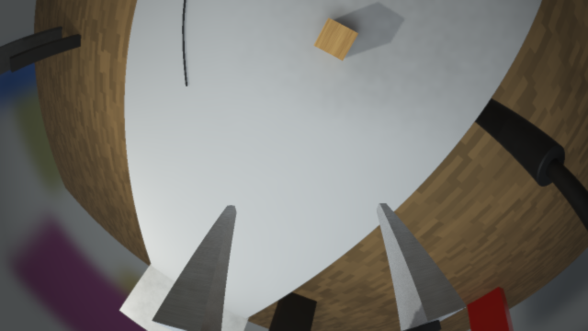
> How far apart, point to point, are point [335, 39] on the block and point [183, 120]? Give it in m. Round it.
Roughly 0.29 m
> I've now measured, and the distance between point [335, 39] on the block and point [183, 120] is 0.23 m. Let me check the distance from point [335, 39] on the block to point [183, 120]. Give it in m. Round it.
0.23 m
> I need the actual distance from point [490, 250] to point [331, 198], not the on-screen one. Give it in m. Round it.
Roughly 1.55 m
